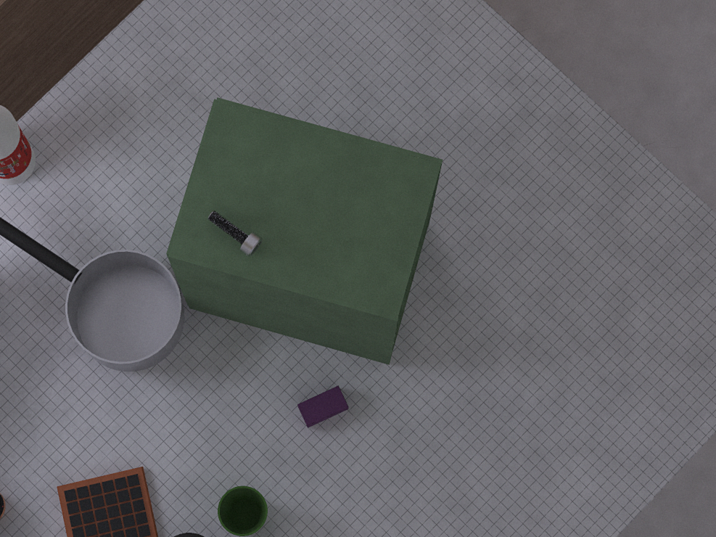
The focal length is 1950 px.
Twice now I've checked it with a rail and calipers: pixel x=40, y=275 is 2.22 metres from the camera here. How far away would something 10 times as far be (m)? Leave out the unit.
22.2
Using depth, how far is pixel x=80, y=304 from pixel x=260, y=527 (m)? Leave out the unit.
0.33
